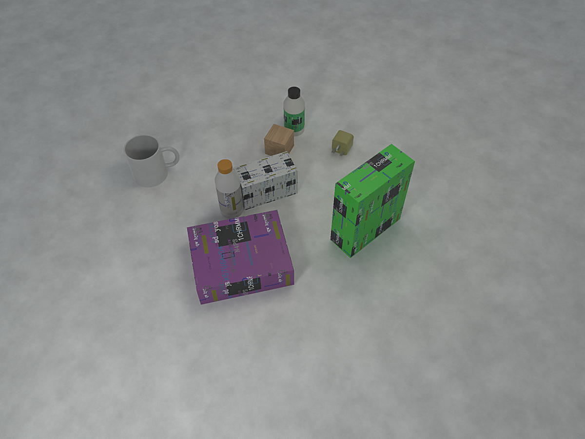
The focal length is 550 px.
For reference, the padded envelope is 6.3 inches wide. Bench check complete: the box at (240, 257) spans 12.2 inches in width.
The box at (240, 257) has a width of 12.2 inches.
